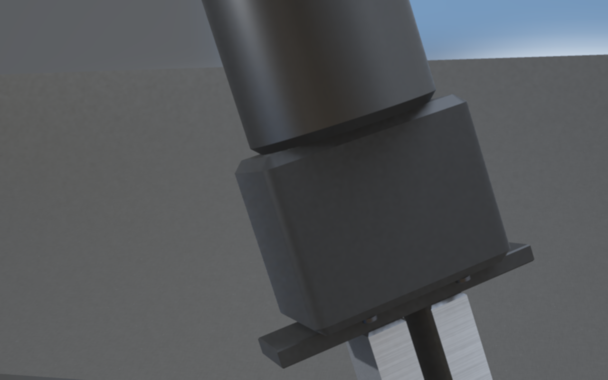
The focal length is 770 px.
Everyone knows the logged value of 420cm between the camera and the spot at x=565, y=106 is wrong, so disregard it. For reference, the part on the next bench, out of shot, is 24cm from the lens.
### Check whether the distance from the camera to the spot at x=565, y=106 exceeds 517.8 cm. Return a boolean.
false

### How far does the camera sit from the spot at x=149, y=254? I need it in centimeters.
256.9 cm

